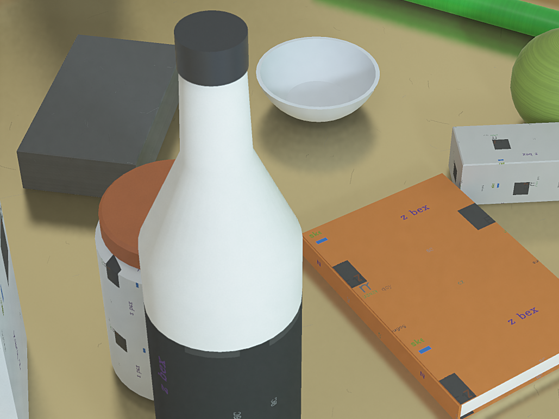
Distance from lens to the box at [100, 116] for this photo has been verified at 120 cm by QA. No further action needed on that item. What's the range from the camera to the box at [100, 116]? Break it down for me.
Depth ≈ 120.0 cm (as stated)
There's nothing to calculate: the depth is 120.0 cm.
